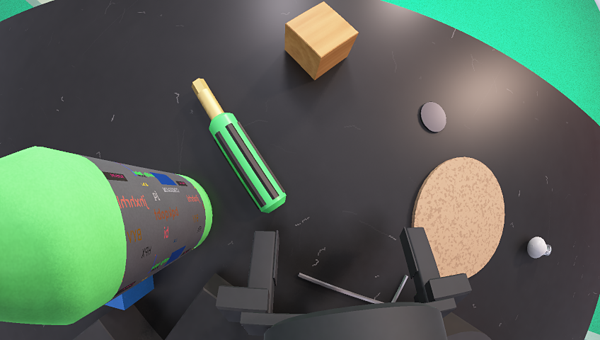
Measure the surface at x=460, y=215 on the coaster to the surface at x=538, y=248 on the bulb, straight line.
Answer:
~10.4 cm.
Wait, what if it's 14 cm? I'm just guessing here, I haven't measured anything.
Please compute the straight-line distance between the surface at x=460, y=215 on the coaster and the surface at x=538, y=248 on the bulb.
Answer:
~10.4 cm.
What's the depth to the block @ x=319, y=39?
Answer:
~13.7 cm.
